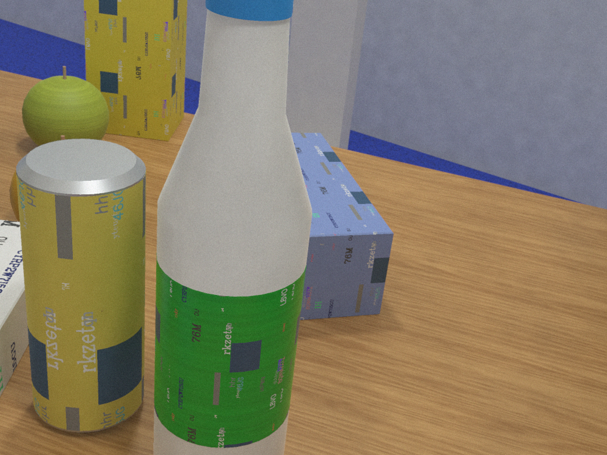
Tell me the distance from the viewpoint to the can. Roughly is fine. 34 cm
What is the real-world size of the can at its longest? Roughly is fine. 14 cm
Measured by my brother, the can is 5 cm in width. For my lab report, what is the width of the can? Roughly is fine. 5 cm
